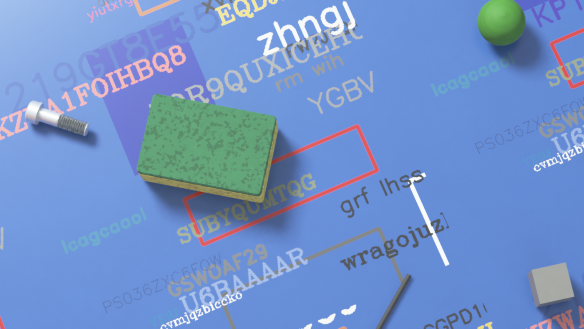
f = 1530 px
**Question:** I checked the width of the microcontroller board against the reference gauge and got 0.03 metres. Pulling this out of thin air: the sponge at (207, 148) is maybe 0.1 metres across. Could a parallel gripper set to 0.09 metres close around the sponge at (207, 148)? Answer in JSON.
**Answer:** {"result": true}

